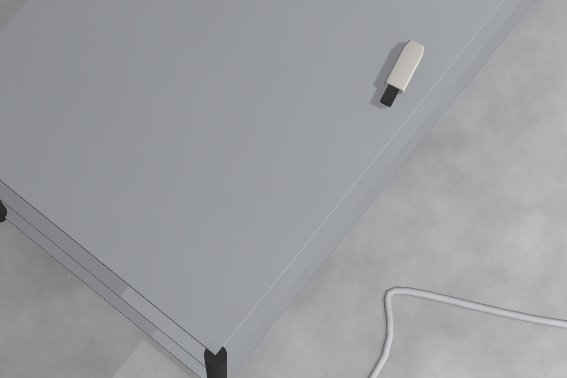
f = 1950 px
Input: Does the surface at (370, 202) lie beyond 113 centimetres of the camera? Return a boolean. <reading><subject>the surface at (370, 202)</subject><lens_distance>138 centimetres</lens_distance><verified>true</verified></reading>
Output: True
